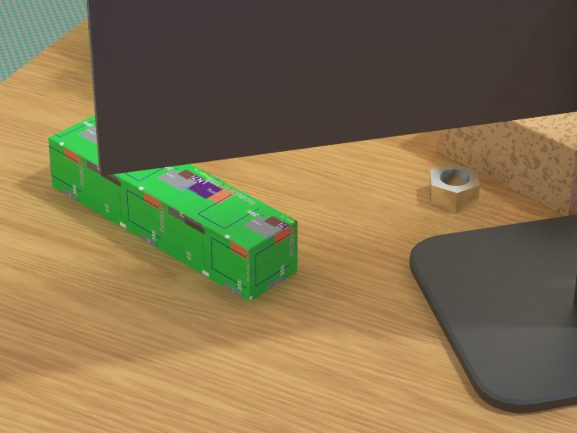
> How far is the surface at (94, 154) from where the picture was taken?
109.4 centimeters.
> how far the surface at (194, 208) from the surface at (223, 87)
18.7 centimeters.
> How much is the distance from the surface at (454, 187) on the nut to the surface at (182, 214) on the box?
18.9 centimeters.
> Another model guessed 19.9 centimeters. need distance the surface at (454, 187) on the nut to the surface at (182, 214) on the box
18.9 centimeters.
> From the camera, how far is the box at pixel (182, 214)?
104 centimeters.
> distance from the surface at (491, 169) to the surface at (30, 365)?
35.4 centimeters.
